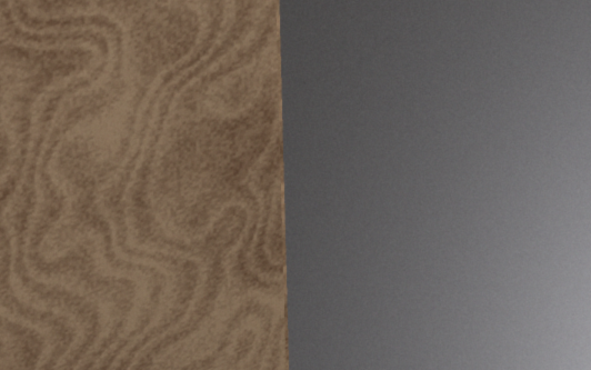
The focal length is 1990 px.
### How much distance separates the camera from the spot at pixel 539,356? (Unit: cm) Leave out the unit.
119.2

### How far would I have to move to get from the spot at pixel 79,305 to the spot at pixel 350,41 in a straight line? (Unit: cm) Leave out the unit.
45.1

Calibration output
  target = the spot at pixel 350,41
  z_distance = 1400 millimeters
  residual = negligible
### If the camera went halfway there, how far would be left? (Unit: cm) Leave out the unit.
70

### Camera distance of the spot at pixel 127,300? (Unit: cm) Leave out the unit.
103.3

